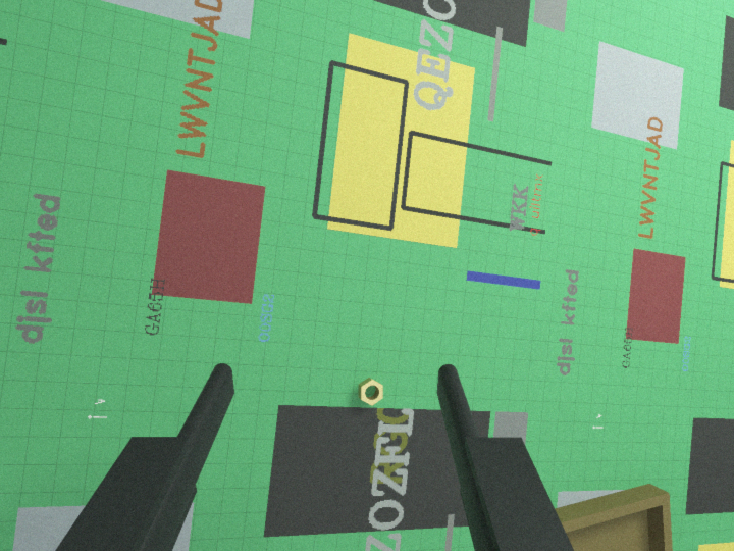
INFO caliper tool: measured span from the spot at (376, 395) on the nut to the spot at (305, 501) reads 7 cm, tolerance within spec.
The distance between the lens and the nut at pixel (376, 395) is 27.1 cm.
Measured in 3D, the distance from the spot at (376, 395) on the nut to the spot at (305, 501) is 7 cm.
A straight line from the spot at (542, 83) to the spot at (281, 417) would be 26.7 cm long.
